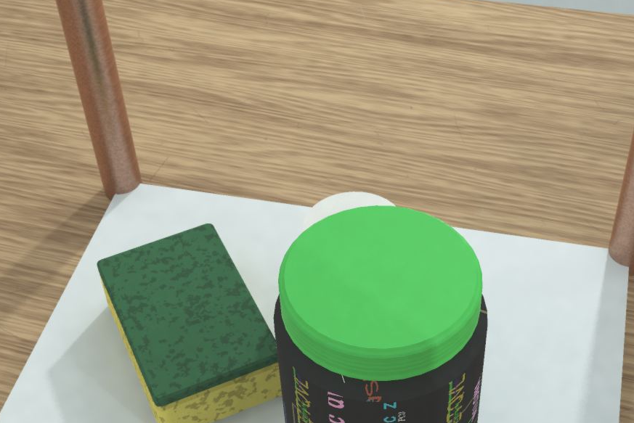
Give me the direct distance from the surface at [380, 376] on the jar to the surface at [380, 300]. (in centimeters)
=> 2.3 centimeters
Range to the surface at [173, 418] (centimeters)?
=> 45.6 centimeters
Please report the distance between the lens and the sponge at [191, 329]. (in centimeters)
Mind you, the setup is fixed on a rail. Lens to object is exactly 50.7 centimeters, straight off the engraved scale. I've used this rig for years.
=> 50.7 centimeters
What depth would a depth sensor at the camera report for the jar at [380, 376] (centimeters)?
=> 35 centimeters
